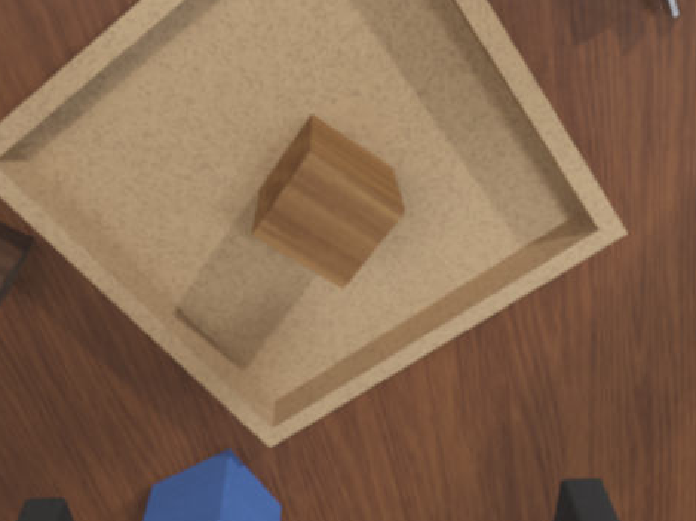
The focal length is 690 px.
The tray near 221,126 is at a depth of 10 in.
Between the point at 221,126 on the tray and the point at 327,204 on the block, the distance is 2 in.
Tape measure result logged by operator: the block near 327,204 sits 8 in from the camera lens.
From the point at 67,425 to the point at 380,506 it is 6 in.
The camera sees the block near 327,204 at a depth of 8 in.
